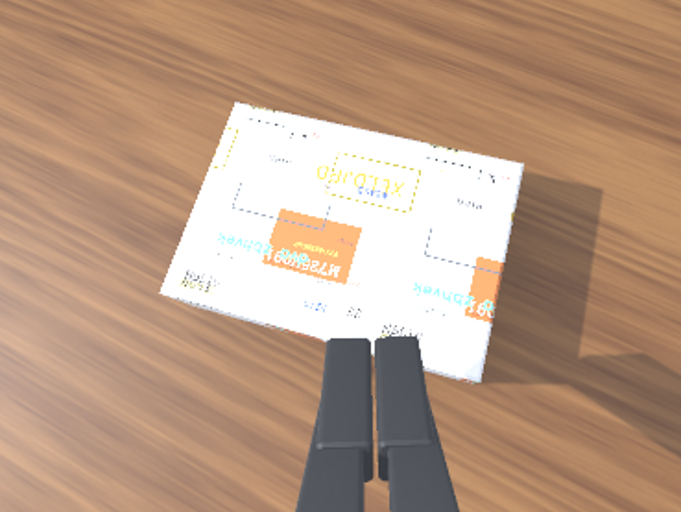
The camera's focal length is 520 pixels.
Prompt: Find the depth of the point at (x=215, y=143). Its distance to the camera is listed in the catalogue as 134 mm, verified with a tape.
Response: Based on your figure, 134 mm.

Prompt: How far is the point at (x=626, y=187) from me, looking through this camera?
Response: 117 mm.

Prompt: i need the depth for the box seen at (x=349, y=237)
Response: 105 mm.

